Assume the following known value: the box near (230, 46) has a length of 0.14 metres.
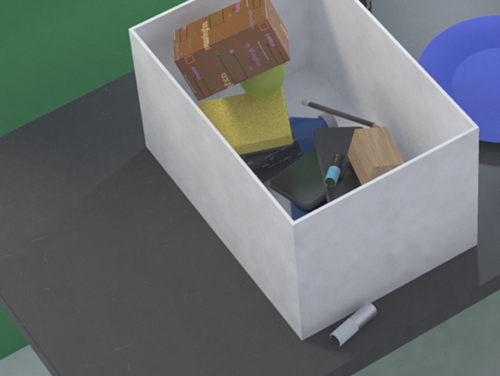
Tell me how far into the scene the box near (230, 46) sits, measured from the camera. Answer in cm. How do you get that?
Real size = 14.0 cm (as stated)
Endpoints: (179, 69), (282, 23)
Size in the image = sqrt((282 - 179)^2 + (69 - 23)^2) = 113 px
Focal length: about 2250 px
Distance from the camera = focal length * real size / size in the image = 2250 * 14.0 / 113 = 278.8 cm
